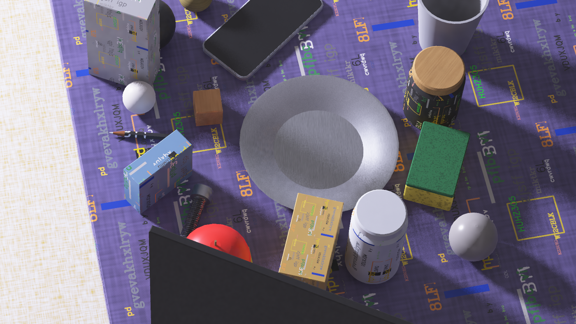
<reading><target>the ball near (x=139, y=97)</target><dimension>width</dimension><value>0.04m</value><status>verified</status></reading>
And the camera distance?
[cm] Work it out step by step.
Physical span ≈ 4.0 cm, as given
Edges: (122, 97), (155, 97)
Apparent span = 155 - 122 = 33 px
Focal length ≈ 2040 px
Depth = focal length × physical span / apparent span = 2040 × 4.0 / 33 = 247.3 cm
